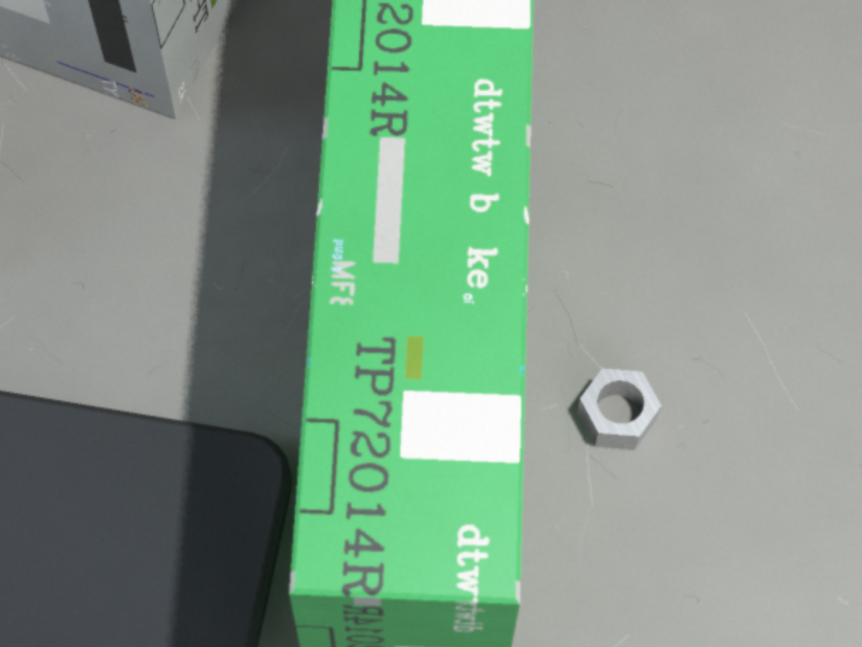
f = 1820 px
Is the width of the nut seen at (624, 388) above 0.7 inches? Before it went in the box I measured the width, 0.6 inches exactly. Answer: No.
